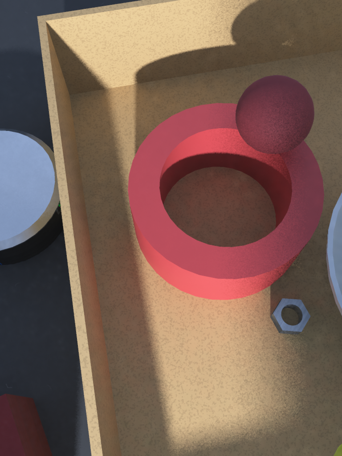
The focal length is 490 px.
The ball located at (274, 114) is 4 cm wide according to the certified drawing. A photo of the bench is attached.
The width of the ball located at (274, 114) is 4 cm.
